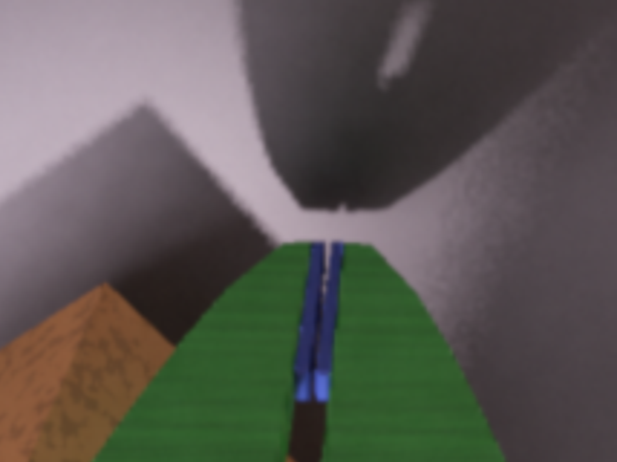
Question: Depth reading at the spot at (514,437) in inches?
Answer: 7.2

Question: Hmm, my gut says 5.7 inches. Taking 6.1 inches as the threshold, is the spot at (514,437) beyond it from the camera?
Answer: Yes

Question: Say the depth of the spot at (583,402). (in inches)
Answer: 7

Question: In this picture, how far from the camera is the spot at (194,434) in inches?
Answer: 4.6

